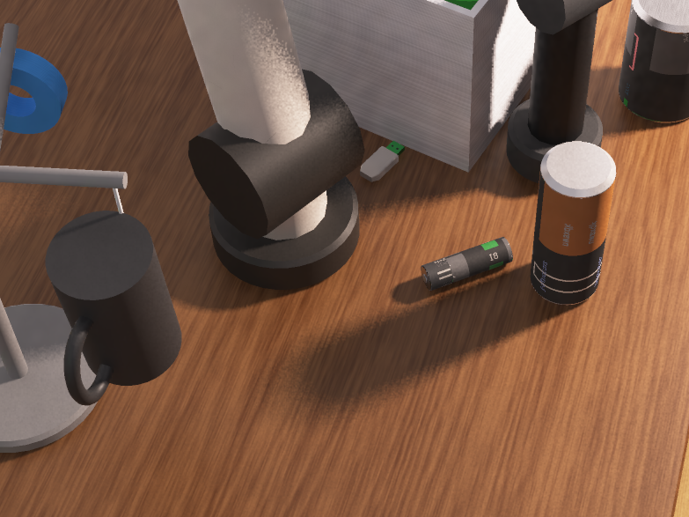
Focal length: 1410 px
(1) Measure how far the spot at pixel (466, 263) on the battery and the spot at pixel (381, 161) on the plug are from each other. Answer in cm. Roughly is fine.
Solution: 13 cm
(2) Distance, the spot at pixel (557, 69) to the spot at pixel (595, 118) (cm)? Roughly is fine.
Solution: 10 cm
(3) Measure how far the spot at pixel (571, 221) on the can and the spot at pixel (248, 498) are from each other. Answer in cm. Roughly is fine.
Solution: 30 cm
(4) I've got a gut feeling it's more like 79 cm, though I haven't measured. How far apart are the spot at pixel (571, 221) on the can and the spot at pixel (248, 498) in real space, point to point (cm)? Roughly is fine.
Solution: 30 cm
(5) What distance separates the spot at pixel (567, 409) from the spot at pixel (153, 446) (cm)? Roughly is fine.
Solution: 30 cm
